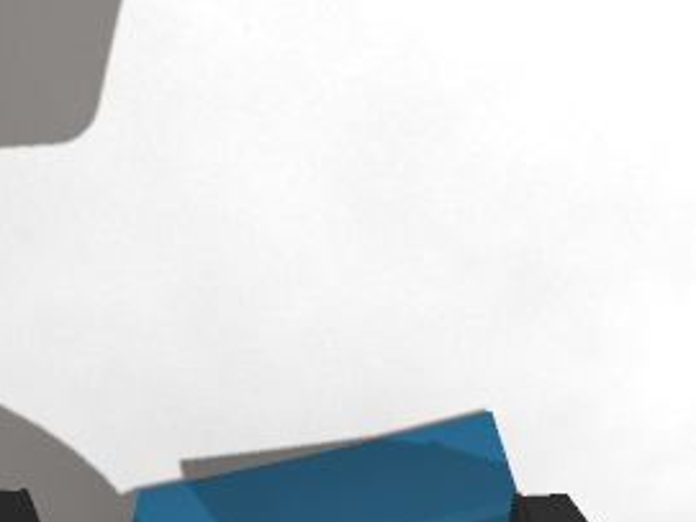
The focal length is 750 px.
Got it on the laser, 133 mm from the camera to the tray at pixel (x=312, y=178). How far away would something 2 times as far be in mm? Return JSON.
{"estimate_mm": 266}
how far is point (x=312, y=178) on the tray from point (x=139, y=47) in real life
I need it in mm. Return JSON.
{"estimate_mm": 38}
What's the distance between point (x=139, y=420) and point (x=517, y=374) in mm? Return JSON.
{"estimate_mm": 82}
